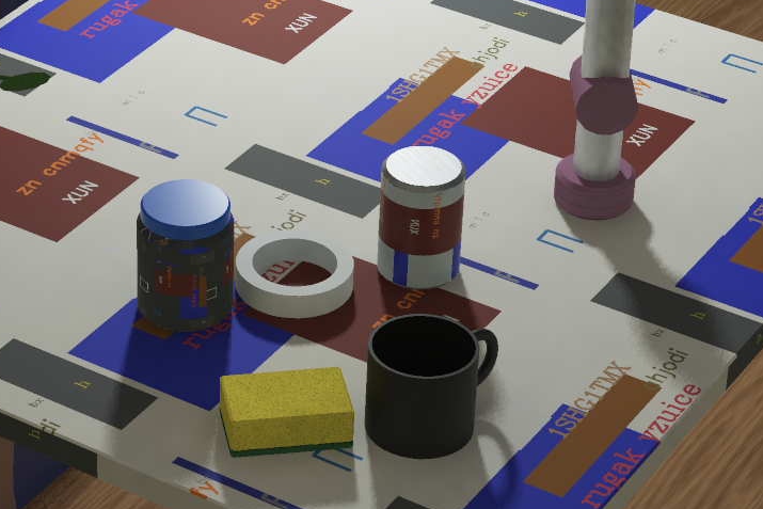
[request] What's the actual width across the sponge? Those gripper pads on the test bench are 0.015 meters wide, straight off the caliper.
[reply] 0.07 meters
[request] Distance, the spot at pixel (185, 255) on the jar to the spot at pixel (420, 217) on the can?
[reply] 0.22 meters
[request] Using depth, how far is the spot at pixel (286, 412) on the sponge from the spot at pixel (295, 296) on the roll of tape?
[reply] 0.19 meters
